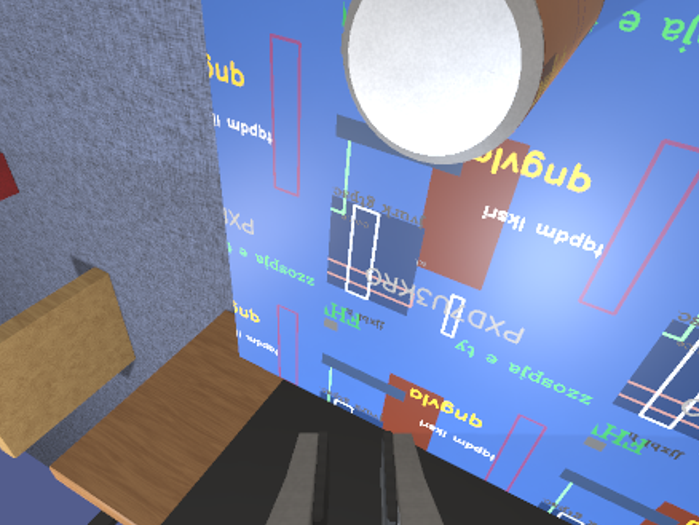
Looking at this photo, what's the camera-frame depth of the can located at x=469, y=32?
4.5 inches
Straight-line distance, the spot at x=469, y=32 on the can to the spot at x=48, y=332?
80.4 inches
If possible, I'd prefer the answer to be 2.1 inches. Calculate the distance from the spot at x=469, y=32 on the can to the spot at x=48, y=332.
80.4 inches
